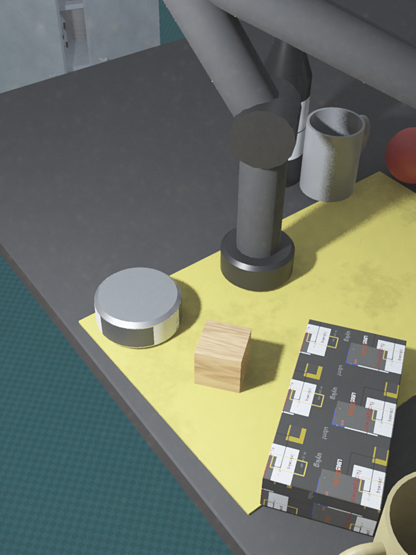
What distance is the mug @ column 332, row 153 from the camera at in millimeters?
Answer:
around 840 mm
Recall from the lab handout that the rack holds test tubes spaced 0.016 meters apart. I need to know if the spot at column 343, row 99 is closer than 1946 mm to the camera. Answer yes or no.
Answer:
yes
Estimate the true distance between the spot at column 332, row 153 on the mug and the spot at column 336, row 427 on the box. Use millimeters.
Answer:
around 360 mm
